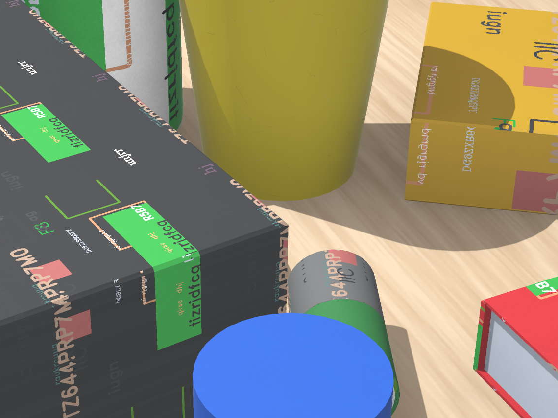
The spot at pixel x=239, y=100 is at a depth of 0.433 m.
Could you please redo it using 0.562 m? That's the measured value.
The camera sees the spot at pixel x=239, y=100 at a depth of 0.562 m.
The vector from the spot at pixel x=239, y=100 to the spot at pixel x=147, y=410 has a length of 0.203 m.
